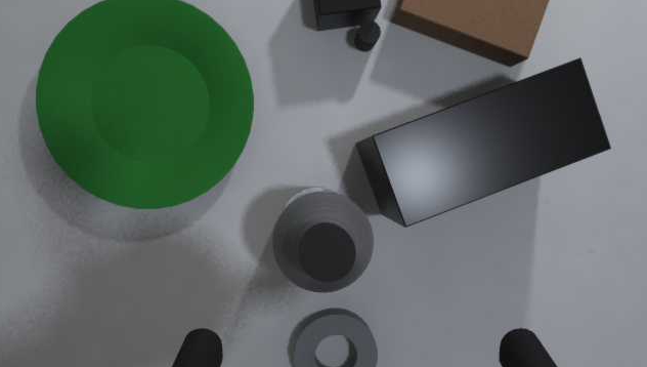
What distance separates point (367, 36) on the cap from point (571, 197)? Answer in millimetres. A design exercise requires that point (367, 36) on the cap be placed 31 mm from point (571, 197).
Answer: 207 mm.
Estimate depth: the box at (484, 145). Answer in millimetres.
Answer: 323 mm.
